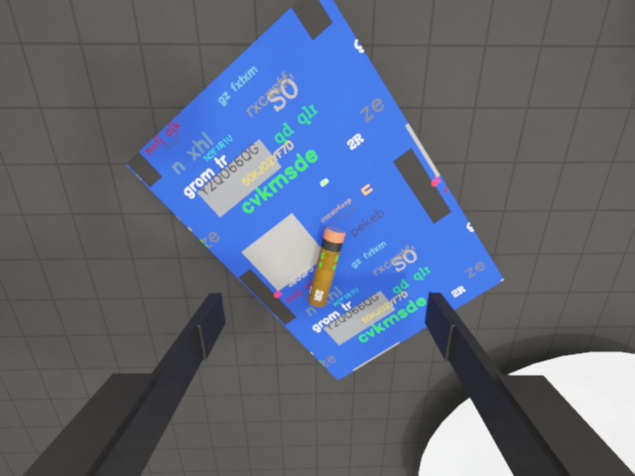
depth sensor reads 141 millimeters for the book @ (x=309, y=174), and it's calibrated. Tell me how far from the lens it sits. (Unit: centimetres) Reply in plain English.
Depth: 14.1 cm.
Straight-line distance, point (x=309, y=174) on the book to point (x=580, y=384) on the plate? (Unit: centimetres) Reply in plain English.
23.8 cm
